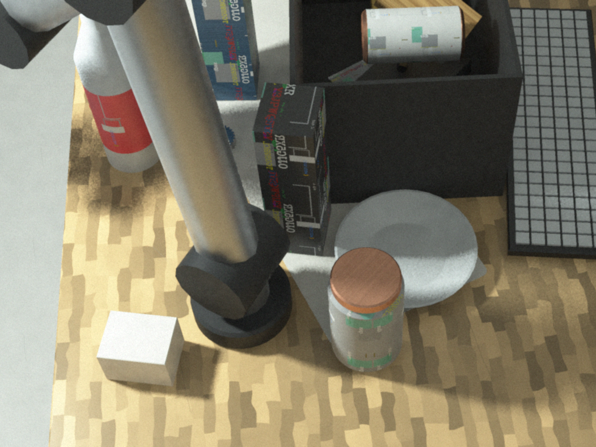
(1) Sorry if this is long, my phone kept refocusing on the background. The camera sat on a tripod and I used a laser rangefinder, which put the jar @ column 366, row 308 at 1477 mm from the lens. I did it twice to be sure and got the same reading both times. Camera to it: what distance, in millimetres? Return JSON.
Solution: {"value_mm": 1477}
